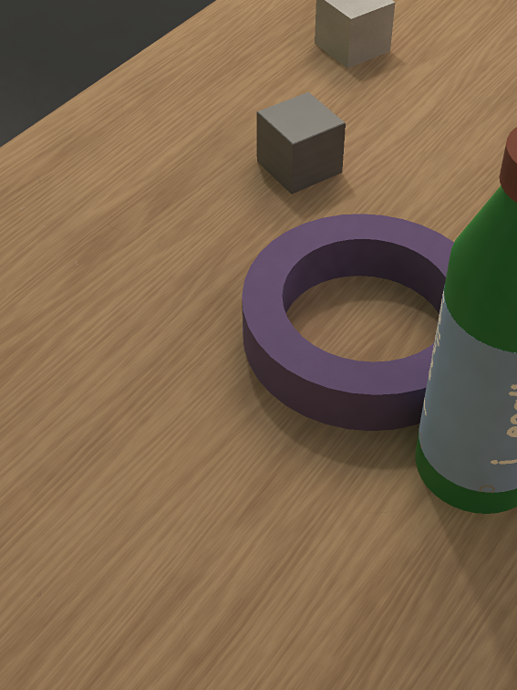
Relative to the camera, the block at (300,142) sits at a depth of 527 mm.
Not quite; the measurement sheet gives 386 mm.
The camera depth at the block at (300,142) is 386 mm.
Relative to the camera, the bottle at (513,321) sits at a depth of 247 mm.
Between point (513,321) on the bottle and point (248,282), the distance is 118 mm.
